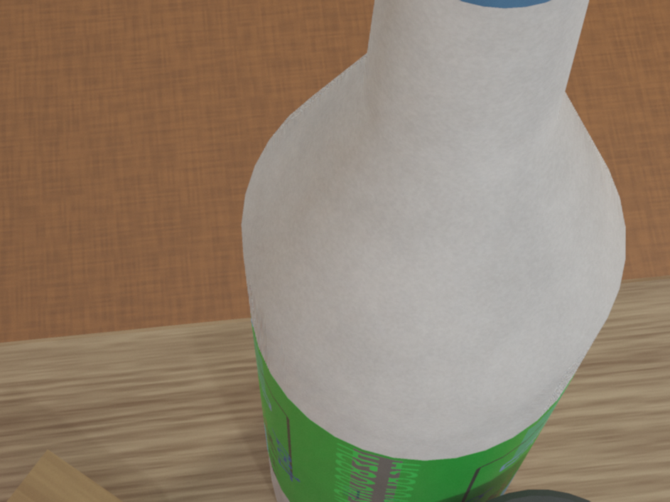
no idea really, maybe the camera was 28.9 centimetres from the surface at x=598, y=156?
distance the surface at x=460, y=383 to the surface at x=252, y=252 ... 4.7 centimetres
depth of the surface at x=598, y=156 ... 24.5 centimetres
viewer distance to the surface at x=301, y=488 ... 34.8 centimetres
